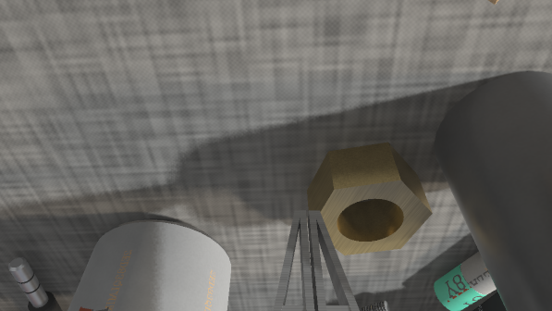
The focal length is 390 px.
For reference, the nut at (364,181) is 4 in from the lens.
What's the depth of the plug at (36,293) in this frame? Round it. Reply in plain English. The camera sees the plug at (36,293) at a depth of 6 in.
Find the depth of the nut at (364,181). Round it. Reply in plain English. The camera is separated from the nut at (364,181) by 4 in.
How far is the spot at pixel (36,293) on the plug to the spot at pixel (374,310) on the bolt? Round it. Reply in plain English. The Euclidean distance from the spot at pixel (36,293) on the plug to the spot at pixel (374,310) on the bolt measures 5 in.
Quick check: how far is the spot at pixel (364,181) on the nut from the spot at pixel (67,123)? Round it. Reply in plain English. The direct distance between the spot at pixel (364,181) on the nut and the spot at pixel (67,123) works out to 3 in.
